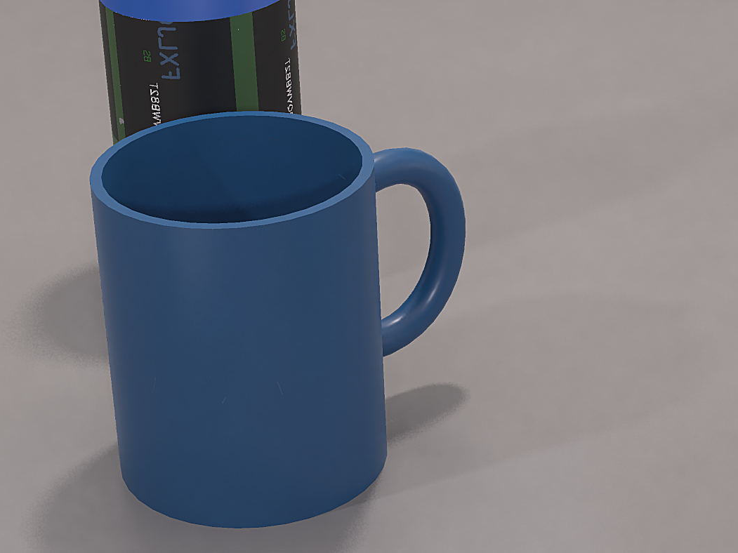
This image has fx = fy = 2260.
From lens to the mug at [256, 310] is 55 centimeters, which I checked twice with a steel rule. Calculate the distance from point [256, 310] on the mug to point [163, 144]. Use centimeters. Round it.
7 centimeters.

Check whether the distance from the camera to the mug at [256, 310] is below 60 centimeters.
Yes.

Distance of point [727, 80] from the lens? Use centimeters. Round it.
83 centimeters.

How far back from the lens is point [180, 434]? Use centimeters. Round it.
57 centimeters.

